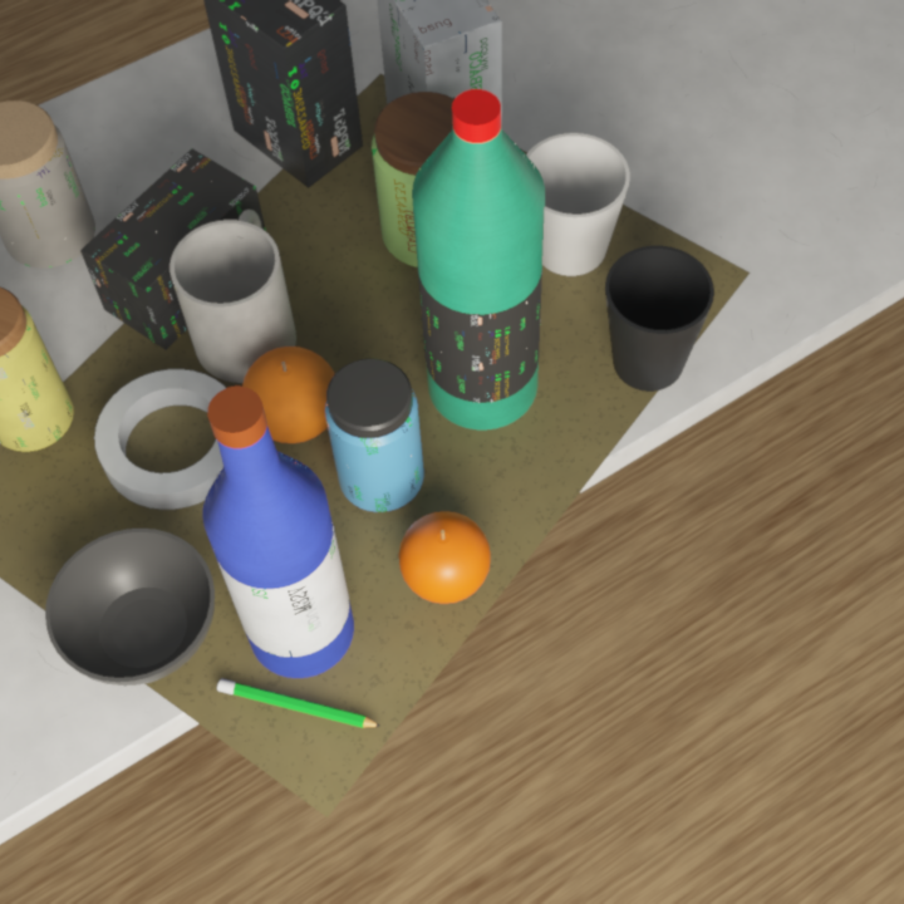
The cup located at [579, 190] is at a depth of 47.7 in.
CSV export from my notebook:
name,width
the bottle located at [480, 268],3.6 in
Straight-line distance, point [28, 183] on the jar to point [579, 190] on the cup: 18.9 in.
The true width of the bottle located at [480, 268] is 3.6 in.
